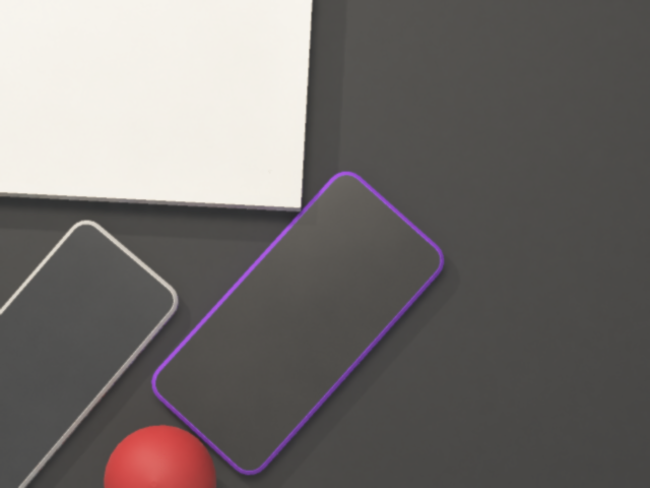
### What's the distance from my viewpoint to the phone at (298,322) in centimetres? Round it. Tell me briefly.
Roughly 79 centimeters from the viewpoint.

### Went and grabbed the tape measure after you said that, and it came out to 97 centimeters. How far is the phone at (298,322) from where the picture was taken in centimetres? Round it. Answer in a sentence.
That's 97 centimeters.

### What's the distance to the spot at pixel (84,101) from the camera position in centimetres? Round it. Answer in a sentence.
It's 99 centimeters away.

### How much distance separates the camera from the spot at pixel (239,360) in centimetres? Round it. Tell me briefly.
97 centimeters from the camera.

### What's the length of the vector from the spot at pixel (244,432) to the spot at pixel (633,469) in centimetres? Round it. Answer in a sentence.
I get 25 centimeters.

